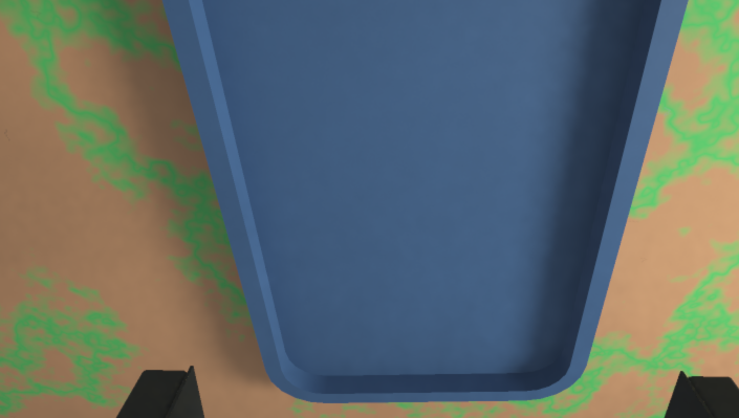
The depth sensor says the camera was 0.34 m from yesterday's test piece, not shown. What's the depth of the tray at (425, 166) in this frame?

The camera is 0.174 m from the tray at (425, 166).

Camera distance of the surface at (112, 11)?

The surface at (112, 11) sits about 0.154 m away.

